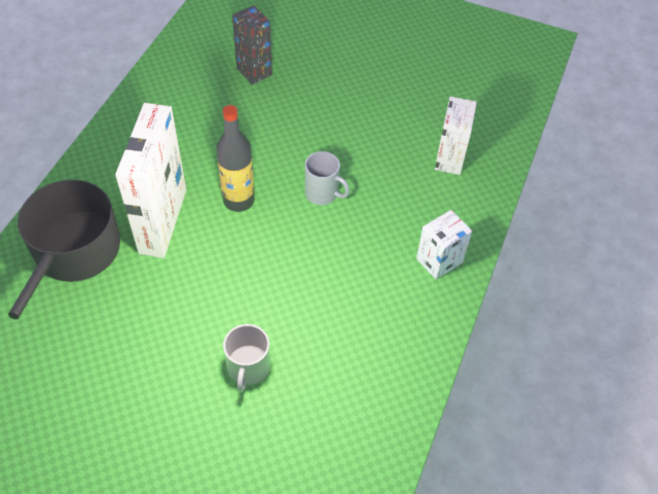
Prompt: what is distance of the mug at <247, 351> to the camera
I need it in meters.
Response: approximately 1.72 meters

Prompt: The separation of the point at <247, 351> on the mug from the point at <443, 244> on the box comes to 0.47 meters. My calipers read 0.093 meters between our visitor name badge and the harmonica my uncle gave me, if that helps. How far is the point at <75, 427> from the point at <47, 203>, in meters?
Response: approximately 0.52 meters

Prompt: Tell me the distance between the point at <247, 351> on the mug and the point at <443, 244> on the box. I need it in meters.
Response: 0.47 meters

